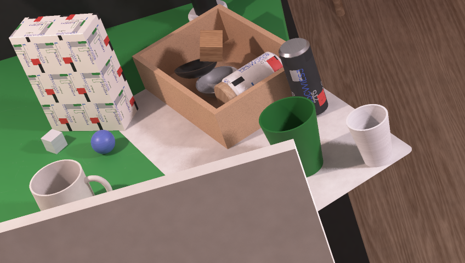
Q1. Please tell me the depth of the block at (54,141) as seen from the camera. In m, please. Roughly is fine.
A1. 2.2 m.

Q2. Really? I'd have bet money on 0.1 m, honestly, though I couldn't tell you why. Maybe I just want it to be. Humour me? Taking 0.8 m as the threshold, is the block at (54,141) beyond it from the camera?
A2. Yes.

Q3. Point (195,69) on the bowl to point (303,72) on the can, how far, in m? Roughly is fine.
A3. 0.3 m.

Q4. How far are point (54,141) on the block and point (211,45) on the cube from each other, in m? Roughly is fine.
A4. 0.3 m.

